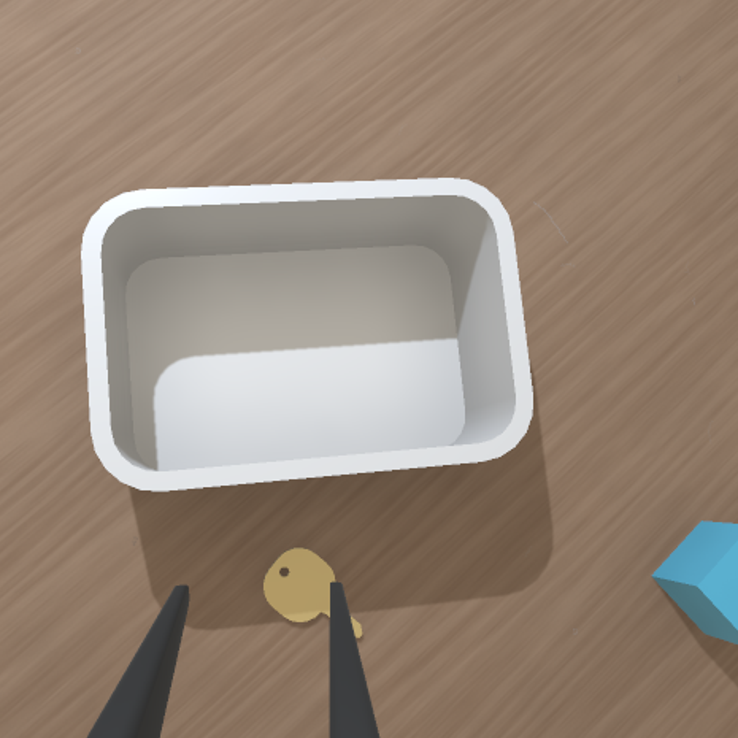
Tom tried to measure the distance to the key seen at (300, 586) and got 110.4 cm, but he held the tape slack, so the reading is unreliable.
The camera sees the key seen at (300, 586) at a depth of 31.5 cm.
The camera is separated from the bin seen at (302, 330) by 33.1 cm.
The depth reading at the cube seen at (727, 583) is 31.4 cm.
